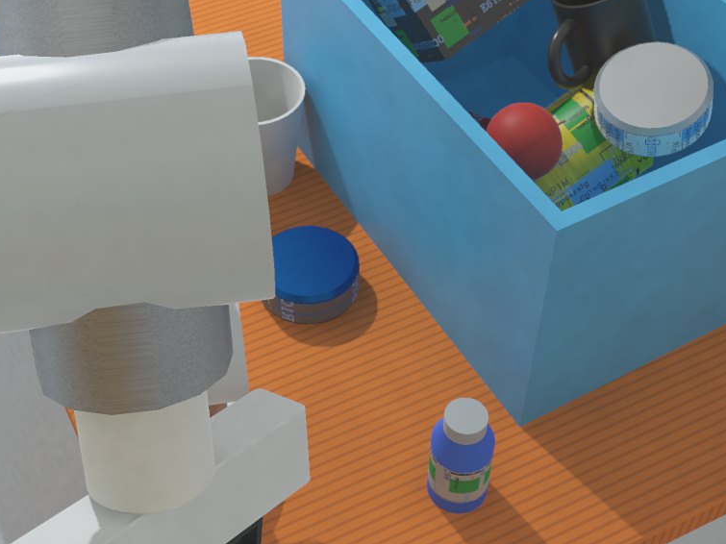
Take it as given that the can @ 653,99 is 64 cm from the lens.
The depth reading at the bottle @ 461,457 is 59.9 cm.
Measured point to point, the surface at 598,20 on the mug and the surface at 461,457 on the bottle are 24.7 cm apart.
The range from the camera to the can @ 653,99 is 64 cm.
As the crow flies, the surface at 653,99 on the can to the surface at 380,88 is 14.4 cm.
